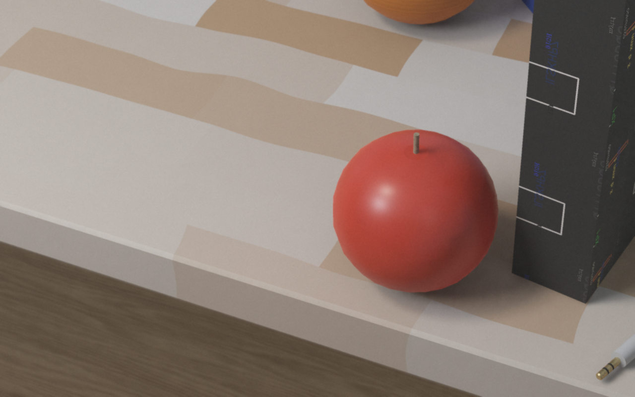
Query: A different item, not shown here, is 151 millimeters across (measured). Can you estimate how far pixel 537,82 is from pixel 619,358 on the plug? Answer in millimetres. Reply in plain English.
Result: Close to 127 millimeters.
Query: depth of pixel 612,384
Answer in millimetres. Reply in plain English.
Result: About 618 millimeters.
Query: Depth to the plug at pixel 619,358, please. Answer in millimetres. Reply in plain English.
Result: About 622 millimeters from the camera.
